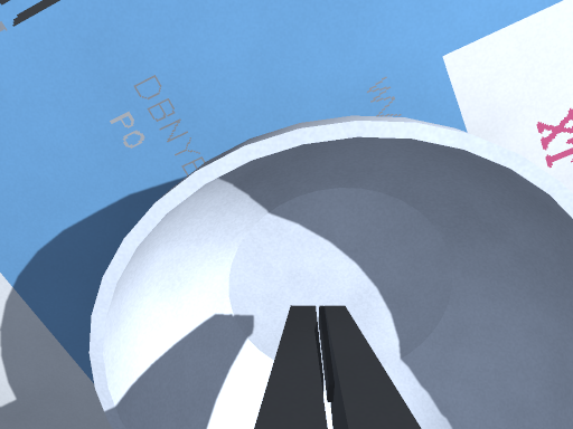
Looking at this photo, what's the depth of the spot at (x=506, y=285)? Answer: 13.5 centimeters.
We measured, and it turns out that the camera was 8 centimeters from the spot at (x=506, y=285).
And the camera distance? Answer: 8 centimeters.
